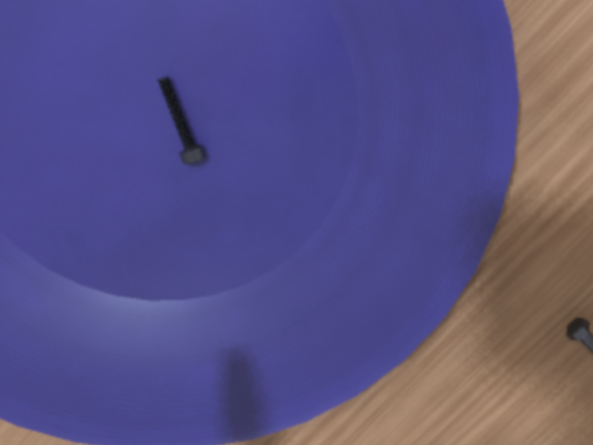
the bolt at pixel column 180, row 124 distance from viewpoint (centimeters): 25.9
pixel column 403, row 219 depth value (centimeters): 26.4
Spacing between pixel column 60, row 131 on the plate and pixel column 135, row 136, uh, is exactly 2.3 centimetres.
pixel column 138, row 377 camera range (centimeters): 28.5
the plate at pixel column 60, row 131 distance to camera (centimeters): 26.6
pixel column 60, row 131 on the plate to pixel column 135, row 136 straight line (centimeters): 2.3
